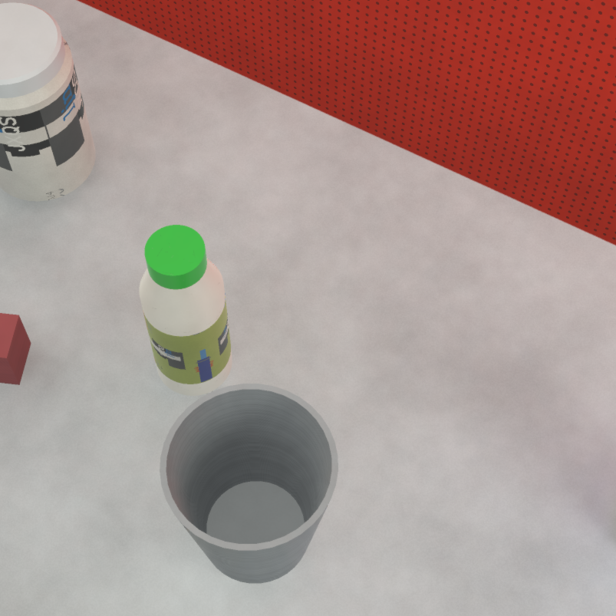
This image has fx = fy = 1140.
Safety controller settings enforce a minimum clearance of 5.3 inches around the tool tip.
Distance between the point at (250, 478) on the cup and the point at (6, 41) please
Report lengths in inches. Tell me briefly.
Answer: Estimated: 11 inches.
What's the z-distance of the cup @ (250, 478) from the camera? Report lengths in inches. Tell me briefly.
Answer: Depth: 24.4 inches.
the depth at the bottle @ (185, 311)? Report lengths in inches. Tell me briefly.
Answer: 22.6 inches or so.
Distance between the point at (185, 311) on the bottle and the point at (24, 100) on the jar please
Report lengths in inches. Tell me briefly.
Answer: roughly 6.5 inches
